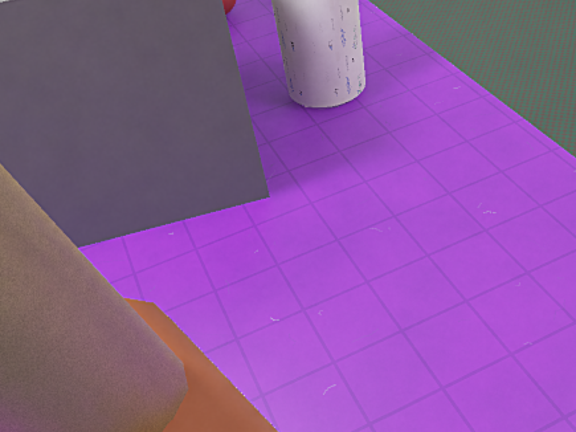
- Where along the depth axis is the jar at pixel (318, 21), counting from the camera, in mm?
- Roughly 617 millimeters.
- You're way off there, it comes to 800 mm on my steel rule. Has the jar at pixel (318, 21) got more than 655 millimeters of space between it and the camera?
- Yes
